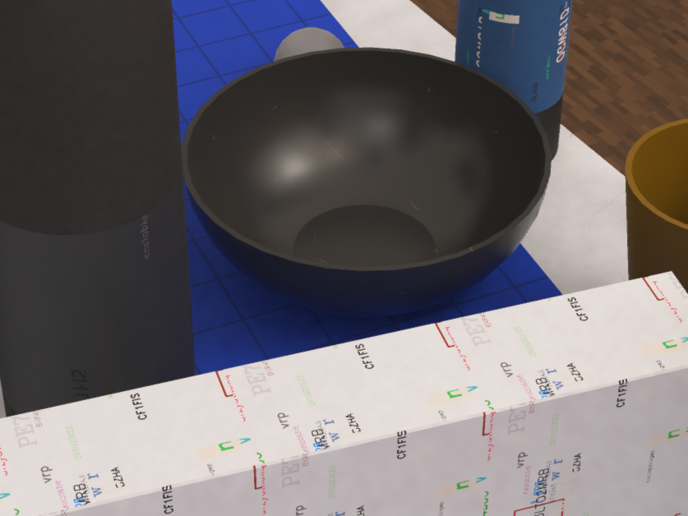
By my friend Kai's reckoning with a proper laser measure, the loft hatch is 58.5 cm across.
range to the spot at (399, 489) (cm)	65.3
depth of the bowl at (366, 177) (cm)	102.5
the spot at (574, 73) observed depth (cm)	251.3
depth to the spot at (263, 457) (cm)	62.7
